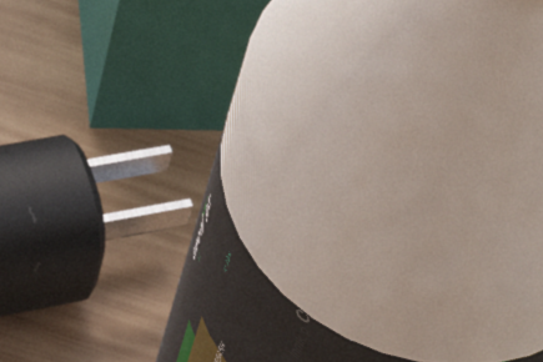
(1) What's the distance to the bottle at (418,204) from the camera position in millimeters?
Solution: 425 mm
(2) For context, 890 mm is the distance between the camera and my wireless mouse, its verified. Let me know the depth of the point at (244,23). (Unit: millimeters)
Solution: 583 mm
